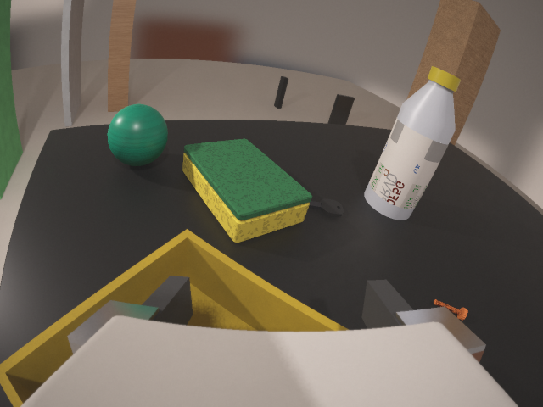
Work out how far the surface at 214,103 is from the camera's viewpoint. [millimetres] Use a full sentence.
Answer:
The distance between the lens and the surface at 214,103 is 2342 millimeters.
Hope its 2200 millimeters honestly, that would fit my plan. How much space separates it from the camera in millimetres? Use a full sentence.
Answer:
The distance between the lens and the surface at 214,103 is 2342 millimeters.
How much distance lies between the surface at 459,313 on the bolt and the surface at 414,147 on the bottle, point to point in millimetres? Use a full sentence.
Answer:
In the real scene, the surface at 459,313 on the bolt and the surface at 414,147 on the bottle are separated by 145 millimeters, point to point.
